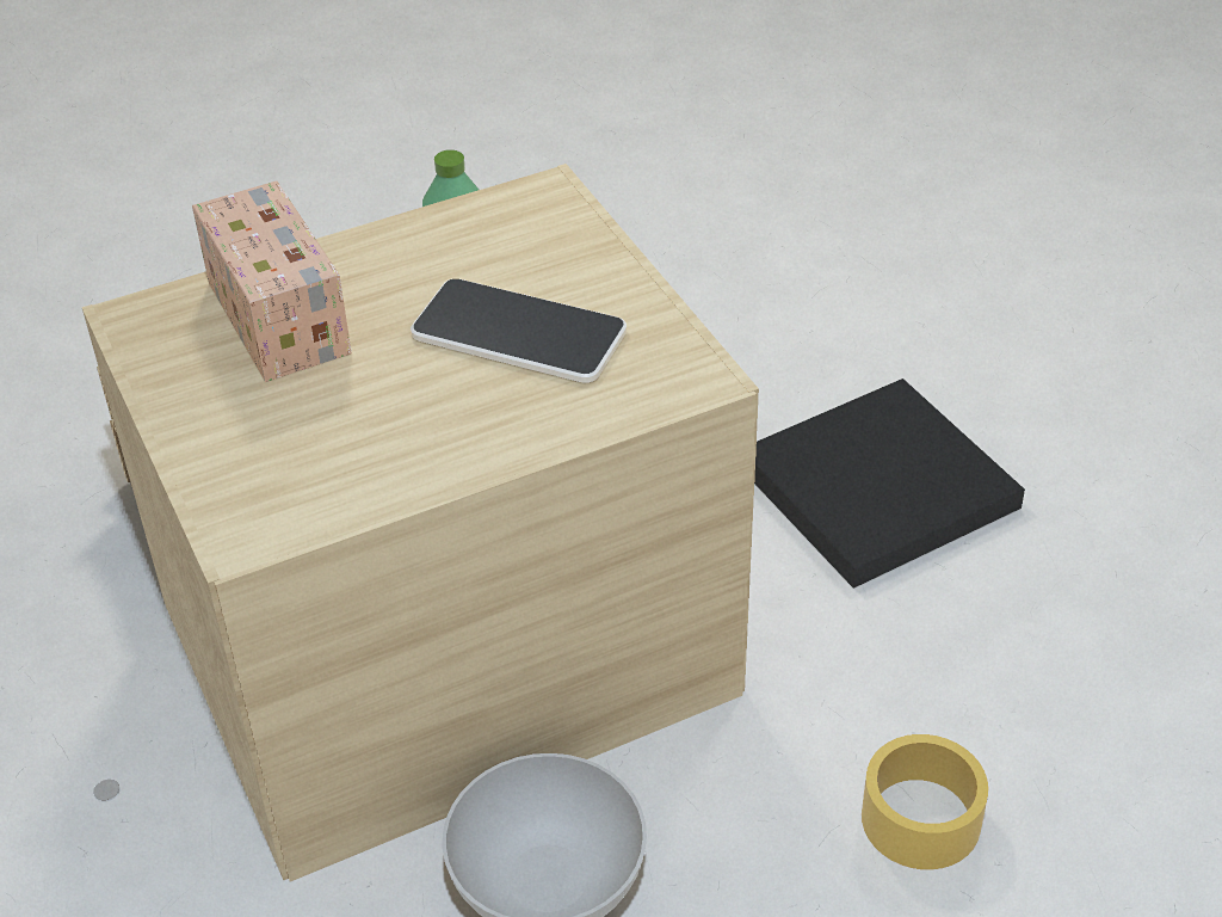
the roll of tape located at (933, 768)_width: 9 centimeters
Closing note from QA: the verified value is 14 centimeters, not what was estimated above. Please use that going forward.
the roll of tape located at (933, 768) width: 14 centimeters
